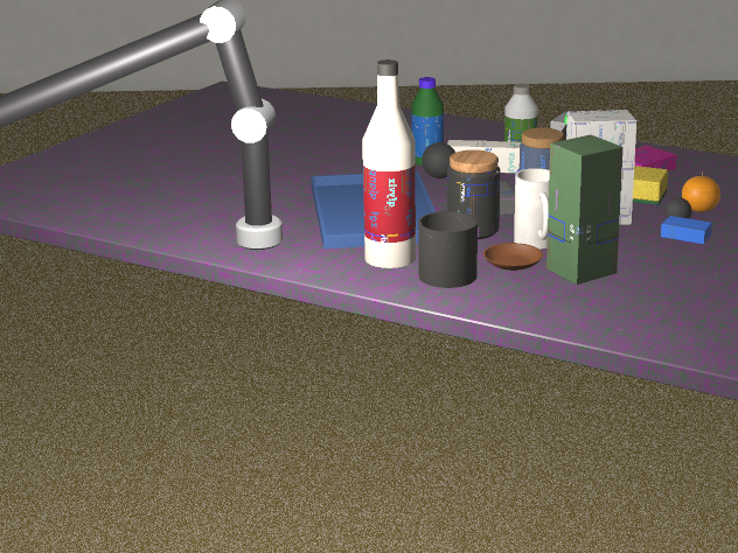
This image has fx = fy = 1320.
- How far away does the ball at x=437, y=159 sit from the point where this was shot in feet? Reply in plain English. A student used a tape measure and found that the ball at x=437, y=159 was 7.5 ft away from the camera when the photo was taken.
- That's 7.5 ft.
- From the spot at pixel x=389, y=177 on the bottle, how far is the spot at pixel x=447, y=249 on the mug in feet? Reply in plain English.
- Straight line: 0.4 ft.
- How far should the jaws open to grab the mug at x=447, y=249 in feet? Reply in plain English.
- 0.3 ft
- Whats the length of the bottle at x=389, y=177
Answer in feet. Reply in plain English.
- It's 1 ft long.
